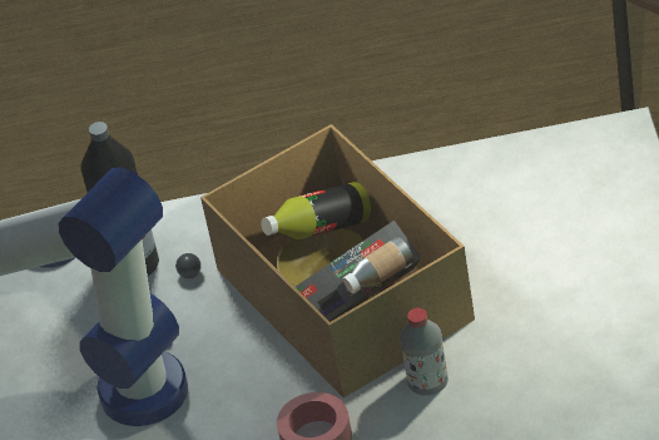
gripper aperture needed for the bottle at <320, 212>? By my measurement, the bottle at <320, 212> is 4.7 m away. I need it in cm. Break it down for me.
Depth = 470.0 cm (from the question)
Edges: (310, 193), (320, 233)
Apparent size = sqrt((320 - 310)**2 + (233 - 193)**2) = 41 px
Focal length ~ 2950 px
Actual size = depth * apparent size / focal length = 470.0 * 41 / 2950 = 6.5 cm
